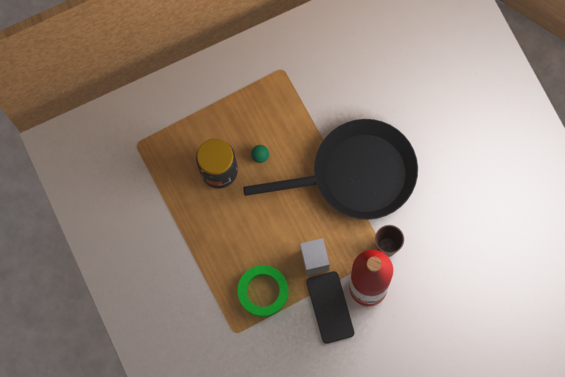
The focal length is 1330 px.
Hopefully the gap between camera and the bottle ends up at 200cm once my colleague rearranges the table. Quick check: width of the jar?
9cm
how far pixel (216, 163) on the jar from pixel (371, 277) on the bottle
46cm
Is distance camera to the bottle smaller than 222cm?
no
